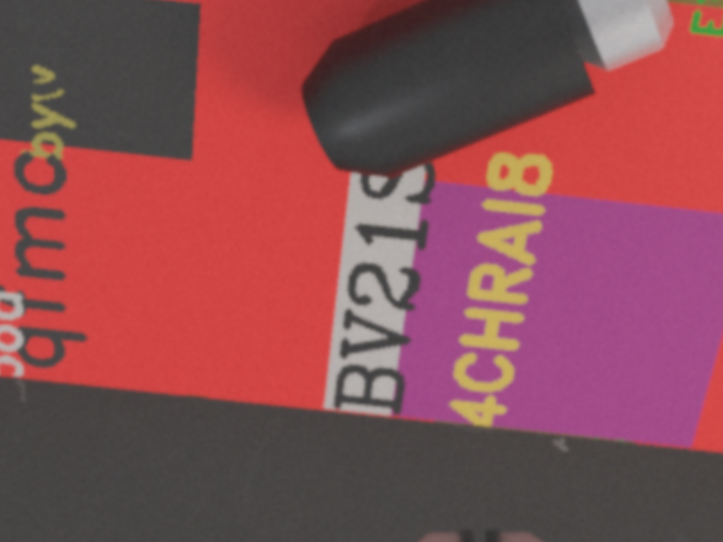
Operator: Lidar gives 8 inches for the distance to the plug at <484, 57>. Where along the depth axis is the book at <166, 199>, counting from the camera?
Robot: about 9.6 inches
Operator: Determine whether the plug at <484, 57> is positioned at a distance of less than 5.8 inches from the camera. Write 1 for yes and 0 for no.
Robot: 0
